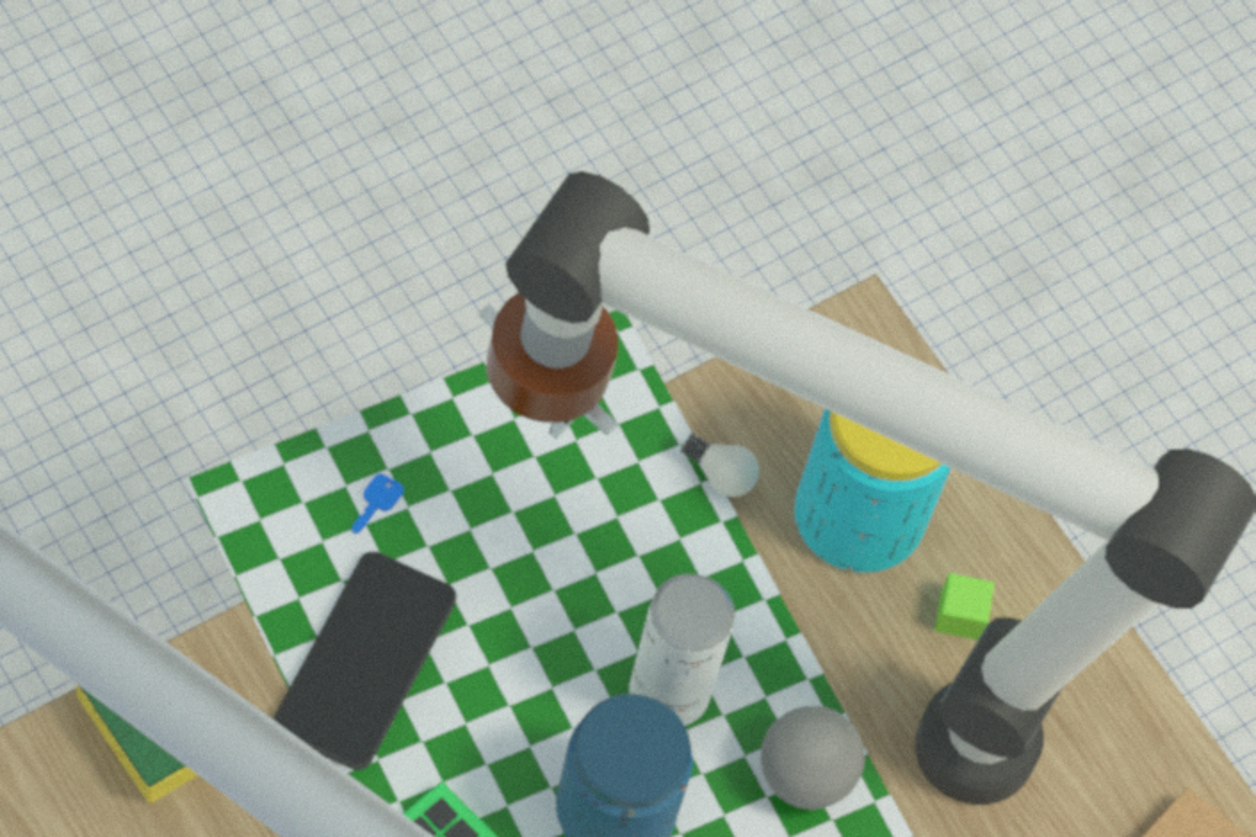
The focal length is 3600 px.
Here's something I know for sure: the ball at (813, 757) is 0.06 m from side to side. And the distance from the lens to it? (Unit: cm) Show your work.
Actual span: about 6.0 cm (given)
Edge pixels: (761, 756), (863, 756)
Span in the image = 863 - 761 = 102 px
Depth = focal length * actual span / span in the image = 3600 * 6.0 / 102 = 211.8 cm
